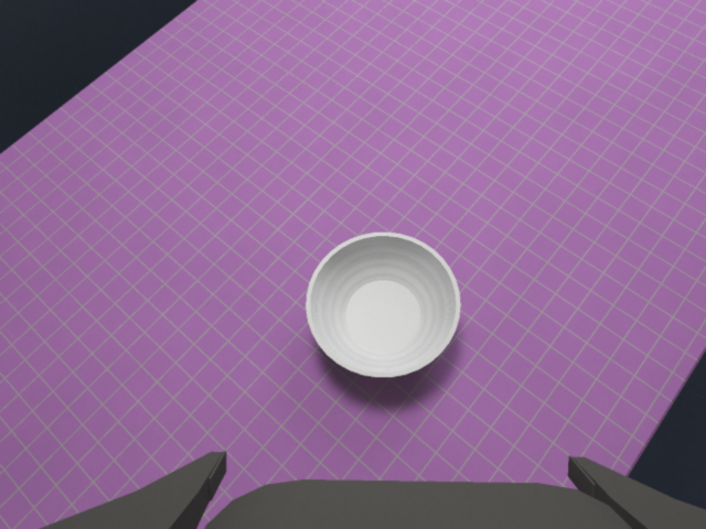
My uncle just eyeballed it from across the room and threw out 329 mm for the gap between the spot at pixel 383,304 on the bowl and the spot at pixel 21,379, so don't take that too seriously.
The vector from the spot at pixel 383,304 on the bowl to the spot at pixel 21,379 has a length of 289 mm.
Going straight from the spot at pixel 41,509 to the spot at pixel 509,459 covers 330 mm.
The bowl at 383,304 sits 408 mm from the camera.
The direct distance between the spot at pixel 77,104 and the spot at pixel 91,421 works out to 318 mm.
